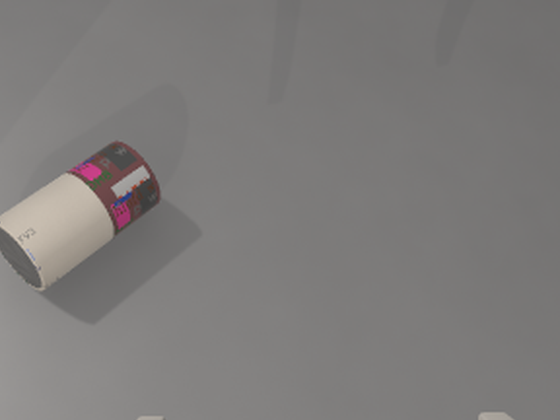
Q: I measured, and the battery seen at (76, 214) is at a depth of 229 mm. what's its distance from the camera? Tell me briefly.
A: In camera coordinates, the battery seen at (76, 214) has a depth of 229 mm.
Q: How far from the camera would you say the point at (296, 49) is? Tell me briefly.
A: The point at (296, 49) sits 337 mm from the camera.
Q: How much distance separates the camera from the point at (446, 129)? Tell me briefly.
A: Relative to the camera, the point at (446, 129) sits at a depth of 336 mm.
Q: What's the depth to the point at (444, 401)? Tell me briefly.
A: The point at (444, 401) is at a depth of 262 mm.
